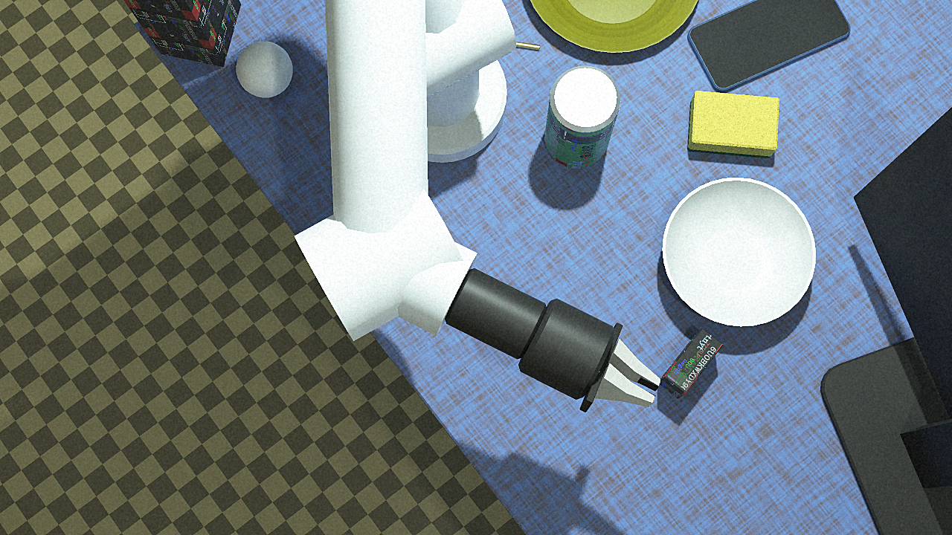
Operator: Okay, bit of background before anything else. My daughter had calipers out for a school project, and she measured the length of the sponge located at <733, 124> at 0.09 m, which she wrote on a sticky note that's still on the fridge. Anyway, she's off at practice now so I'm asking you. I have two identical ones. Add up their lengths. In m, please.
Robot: 0.18
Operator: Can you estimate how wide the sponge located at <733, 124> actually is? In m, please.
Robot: 0.06
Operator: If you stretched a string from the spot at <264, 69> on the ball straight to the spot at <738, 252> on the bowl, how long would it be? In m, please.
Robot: 0.51
